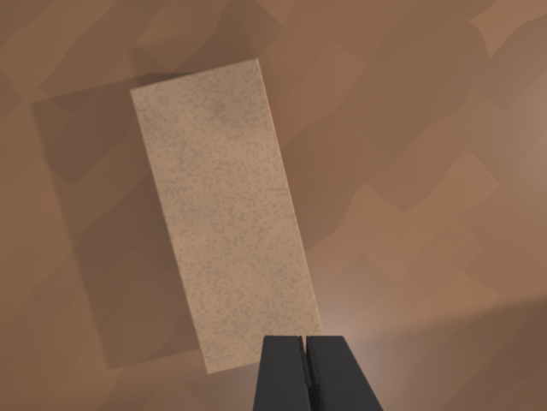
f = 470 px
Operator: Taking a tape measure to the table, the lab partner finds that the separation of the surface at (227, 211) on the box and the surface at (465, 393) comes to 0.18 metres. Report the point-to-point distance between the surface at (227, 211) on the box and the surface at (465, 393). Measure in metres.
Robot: 0.18
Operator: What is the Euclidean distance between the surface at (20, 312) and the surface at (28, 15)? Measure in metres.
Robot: 0.163
